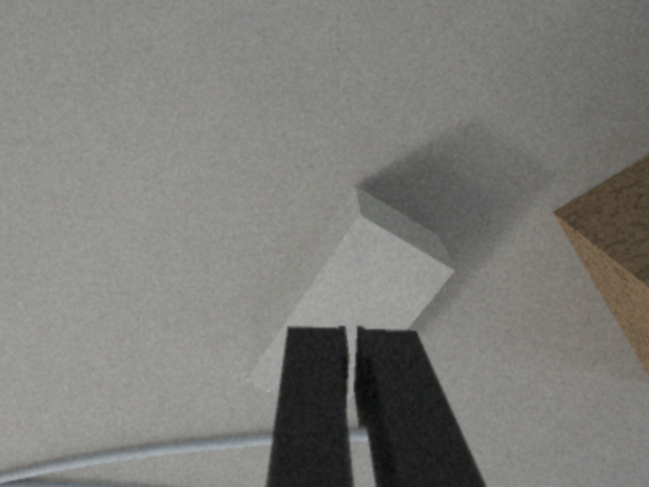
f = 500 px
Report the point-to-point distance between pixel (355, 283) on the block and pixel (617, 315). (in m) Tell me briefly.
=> It's about 0.121 m.
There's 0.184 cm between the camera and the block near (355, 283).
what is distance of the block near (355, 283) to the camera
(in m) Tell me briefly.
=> It looks closer to 0.184 m, so I'd double-check that 0.184 cm.
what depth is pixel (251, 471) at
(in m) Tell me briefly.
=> The camera is 0.269 m from pixel (251, 471).
